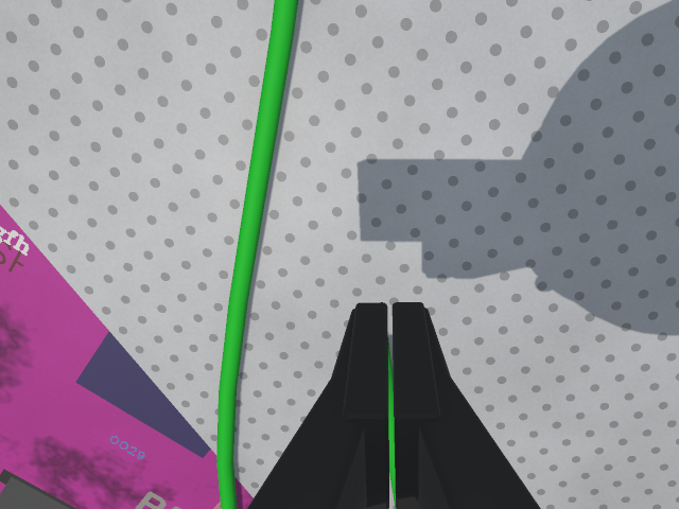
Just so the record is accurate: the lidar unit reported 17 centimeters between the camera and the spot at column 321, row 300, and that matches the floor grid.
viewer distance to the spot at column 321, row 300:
17 centimeters.
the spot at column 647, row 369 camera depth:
16.4 centimeters.
